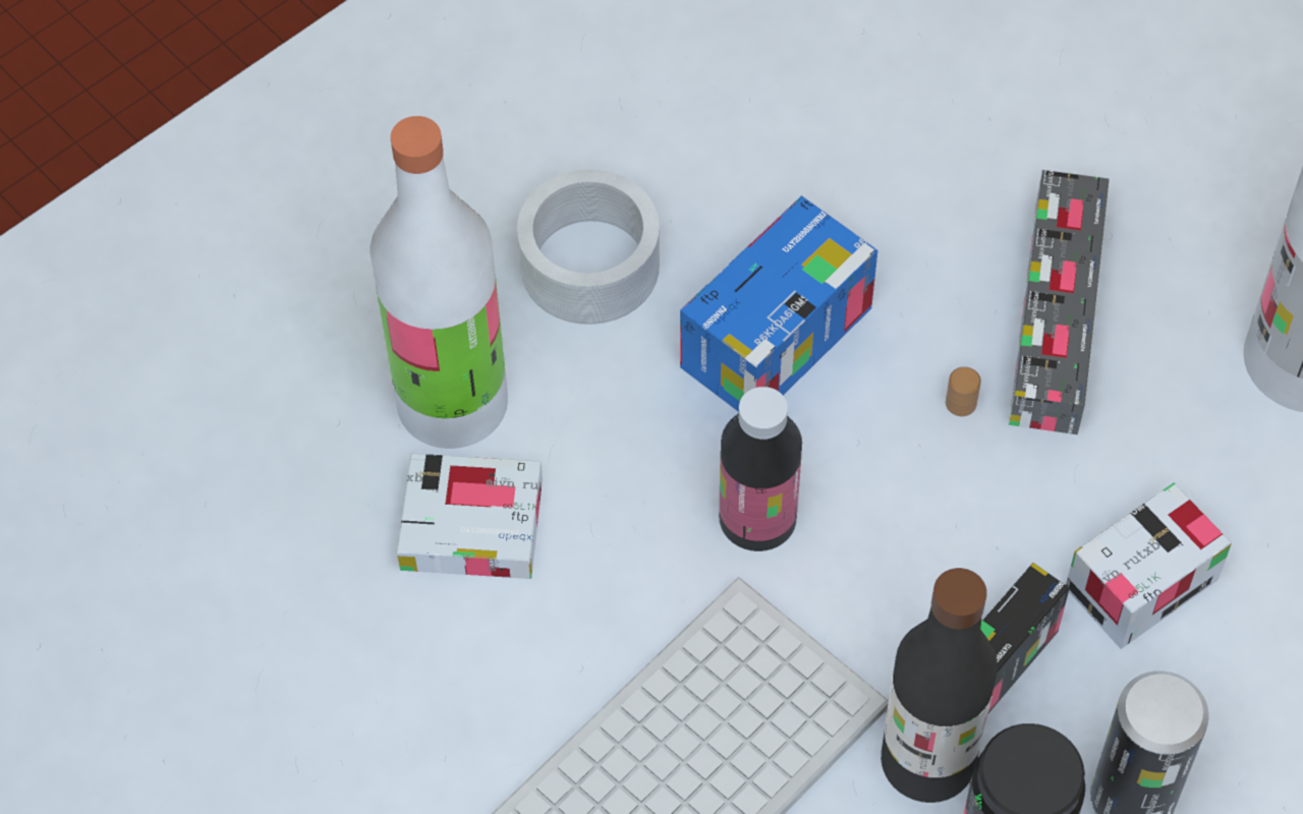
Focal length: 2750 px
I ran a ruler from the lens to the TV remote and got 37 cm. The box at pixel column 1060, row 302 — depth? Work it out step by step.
Actual span ≈ 4.8 cm
Endpoints: (1024, 297), (1095, 306)
Apparent span = sqrt((1095 - 1024)^2 + (306 - 297)^2) = 72 px
Depth = focal length * actual span / apparent span = 2750 * 4.8 / 72 = 183.3 cm
